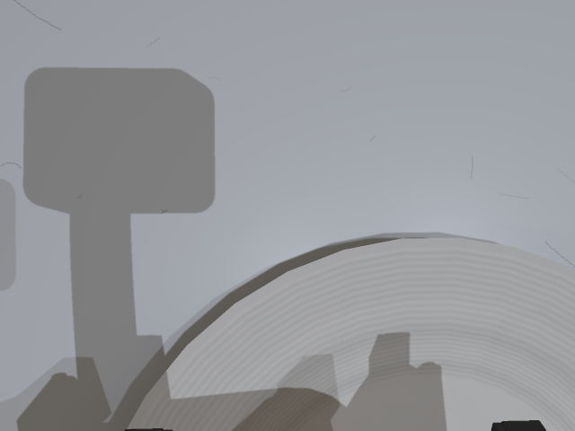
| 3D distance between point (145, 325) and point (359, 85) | 13 cm |
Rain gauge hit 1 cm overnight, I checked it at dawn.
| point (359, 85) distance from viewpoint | 20 cm |
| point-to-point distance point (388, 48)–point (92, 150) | 12 cm |
